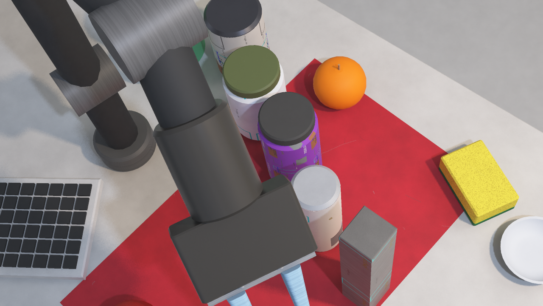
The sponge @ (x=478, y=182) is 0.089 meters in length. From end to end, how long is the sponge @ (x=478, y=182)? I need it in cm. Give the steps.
Actual size = 8.9 cm, as given
Answer: 8.9 cm
